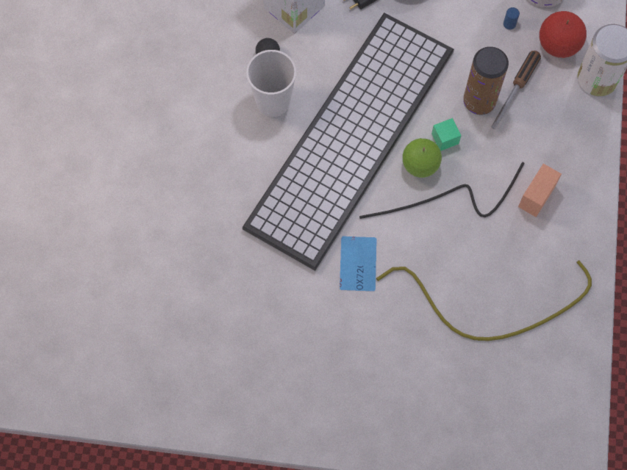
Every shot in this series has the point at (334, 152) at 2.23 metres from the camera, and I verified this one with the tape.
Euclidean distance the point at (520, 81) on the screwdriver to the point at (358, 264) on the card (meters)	0.46
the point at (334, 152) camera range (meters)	2.23
